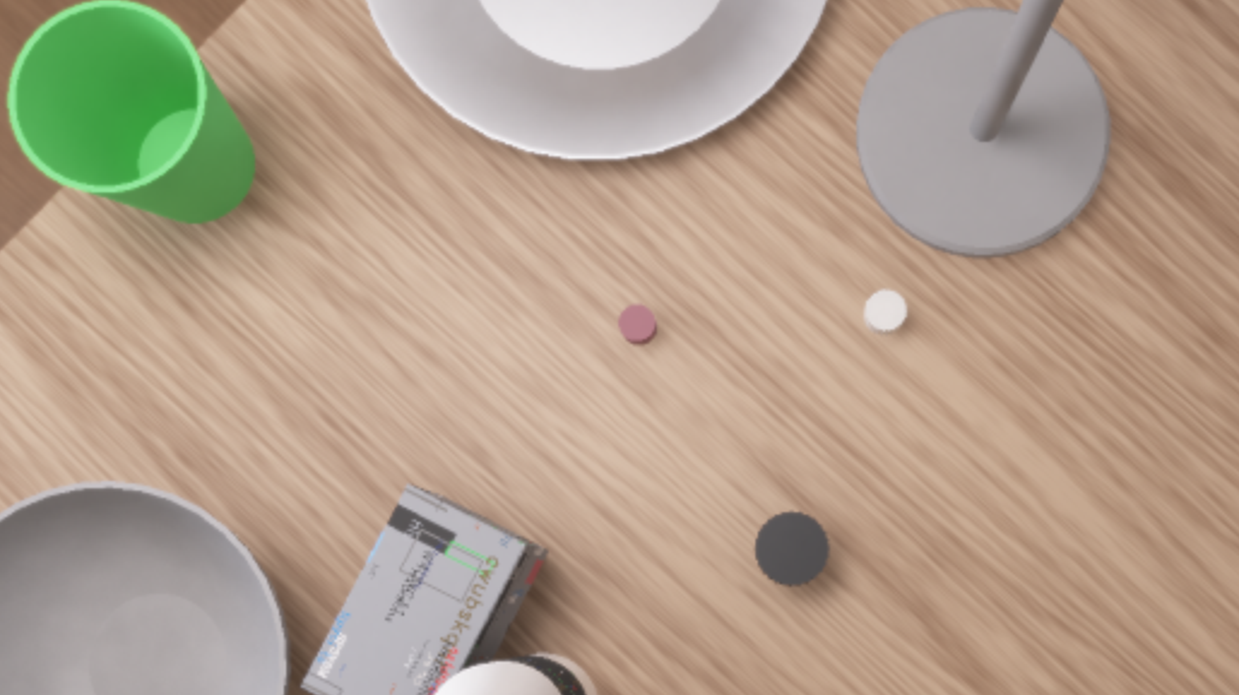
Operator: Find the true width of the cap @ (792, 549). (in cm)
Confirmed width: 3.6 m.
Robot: About 3.6 cm, going by the photo. Is 3.6 m a typo?
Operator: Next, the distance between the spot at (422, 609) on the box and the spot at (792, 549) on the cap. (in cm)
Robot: 18.5 cm
